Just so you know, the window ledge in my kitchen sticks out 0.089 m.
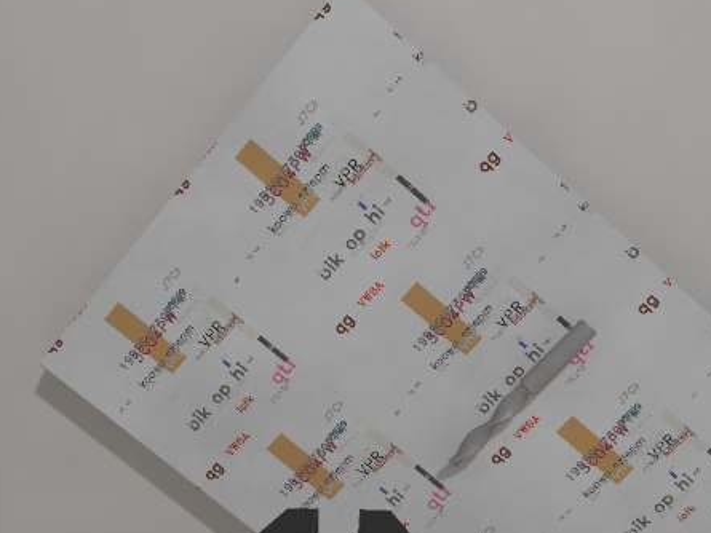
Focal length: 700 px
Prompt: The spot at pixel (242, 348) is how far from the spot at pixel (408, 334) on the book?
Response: Around 0.054 m.

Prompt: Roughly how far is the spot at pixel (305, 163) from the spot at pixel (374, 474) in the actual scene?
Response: The distance is about 0.106 m.

